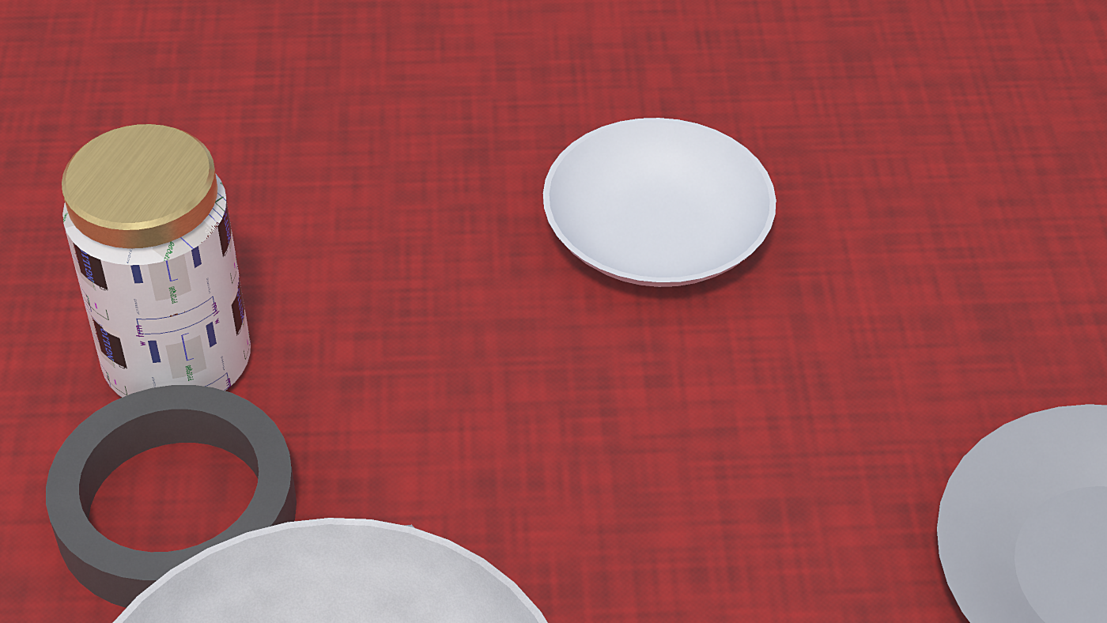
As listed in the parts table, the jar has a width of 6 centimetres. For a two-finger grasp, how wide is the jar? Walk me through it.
Physical size = 6.0 cm (from the question)
There's nothing to calculate: the width is 6.0 cm.
